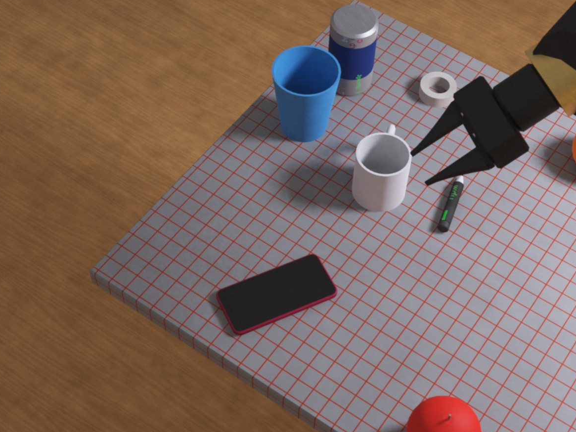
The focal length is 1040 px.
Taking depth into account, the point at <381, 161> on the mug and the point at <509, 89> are 38 centimeters apart.
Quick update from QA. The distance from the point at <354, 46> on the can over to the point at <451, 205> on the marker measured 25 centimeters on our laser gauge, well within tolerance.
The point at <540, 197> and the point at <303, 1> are 140 centimeters apart.
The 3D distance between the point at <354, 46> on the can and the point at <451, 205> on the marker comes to 25 centimeters.
